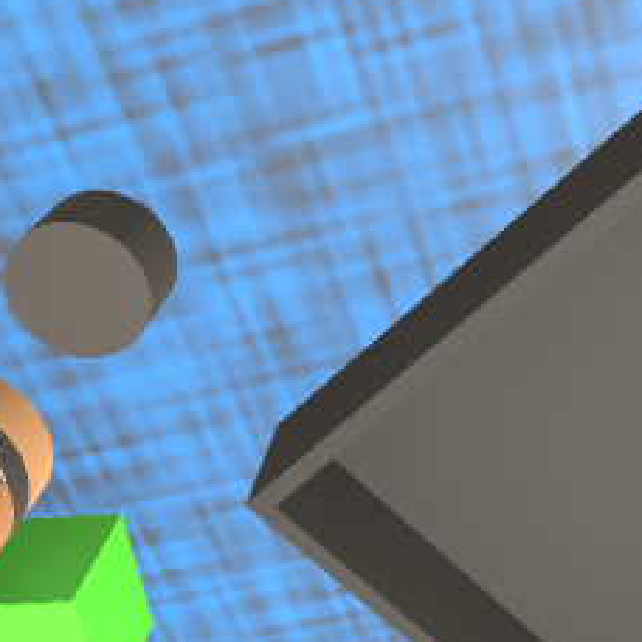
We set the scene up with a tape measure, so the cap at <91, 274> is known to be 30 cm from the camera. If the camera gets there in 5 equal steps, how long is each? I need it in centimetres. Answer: 6 cm
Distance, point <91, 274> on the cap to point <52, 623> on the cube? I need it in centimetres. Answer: 10 cm
